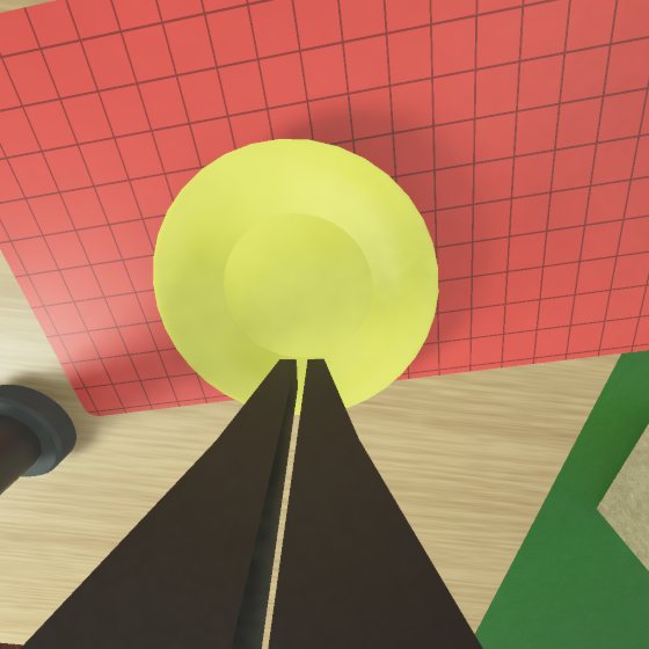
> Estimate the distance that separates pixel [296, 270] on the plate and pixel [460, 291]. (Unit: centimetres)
Roughly 12.5cm
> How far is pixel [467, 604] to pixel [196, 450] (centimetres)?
Roughly 37.9cm
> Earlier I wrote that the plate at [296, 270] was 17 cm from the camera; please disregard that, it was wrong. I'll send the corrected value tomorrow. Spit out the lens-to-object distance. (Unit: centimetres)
Roughly 23.9cm
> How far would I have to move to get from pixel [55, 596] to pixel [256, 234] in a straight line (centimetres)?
Roughly 52.5cm
